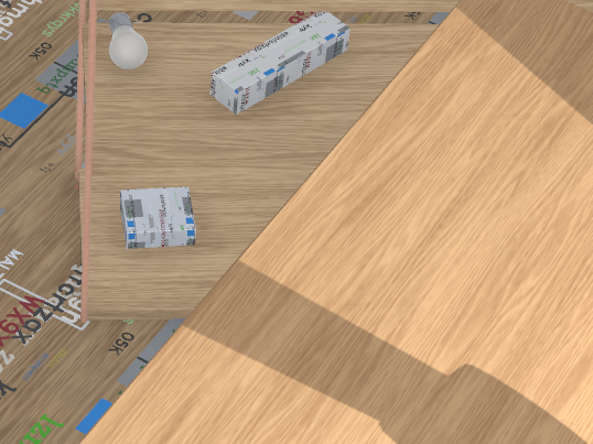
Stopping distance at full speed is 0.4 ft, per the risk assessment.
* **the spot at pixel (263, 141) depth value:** 8 ft
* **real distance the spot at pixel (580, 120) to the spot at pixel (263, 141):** 3 ft
